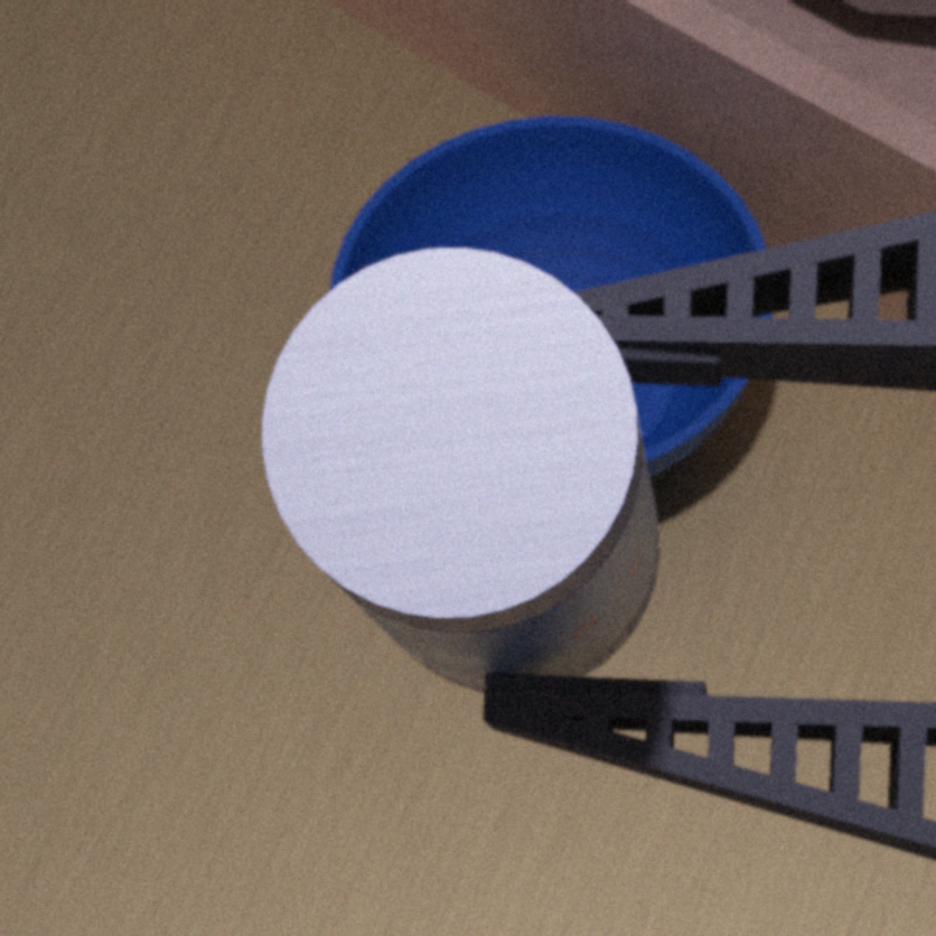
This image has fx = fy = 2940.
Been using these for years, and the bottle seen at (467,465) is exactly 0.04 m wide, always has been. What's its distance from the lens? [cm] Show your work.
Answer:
True size: about 4.0 cm (from the question)
Edge pixels: (279, 505), (641, 437)
Apparent size = sqrt((641 - 279)^2 + (505 - 437)^2) = 368 px
Distance from the camera = focal length * true size / apparent size = 2940 * 4.0 / 368 = 32.0 cm
